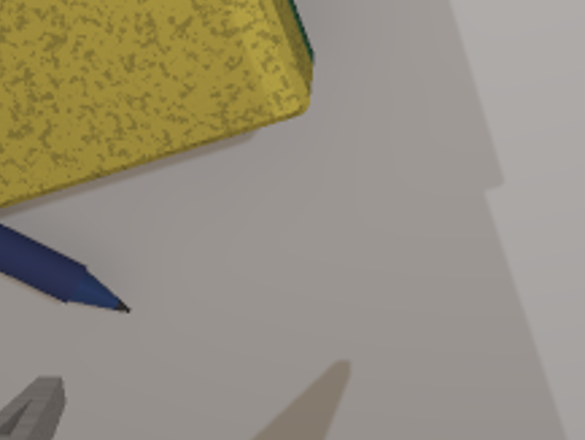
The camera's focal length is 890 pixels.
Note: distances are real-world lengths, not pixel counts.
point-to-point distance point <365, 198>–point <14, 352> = 9.8 centimetres
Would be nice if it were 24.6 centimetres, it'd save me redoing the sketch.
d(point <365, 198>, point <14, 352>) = 9.8 centimetres
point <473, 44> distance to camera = 18.3 centimetres
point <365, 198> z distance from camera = 20.5 centimetres
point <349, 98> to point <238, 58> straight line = 3.8 centimetres
